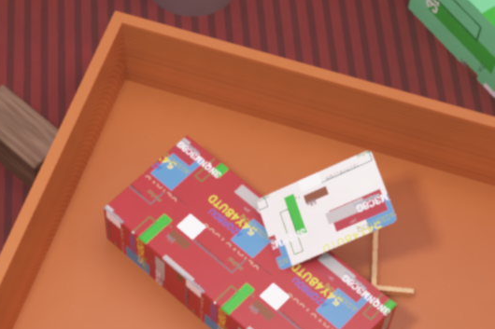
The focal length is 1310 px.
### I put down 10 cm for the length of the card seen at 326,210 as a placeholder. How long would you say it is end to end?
8.5 cm end to end.

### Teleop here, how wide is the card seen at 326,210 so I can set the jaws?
The card seen at 326,210: about 5.2 cm.

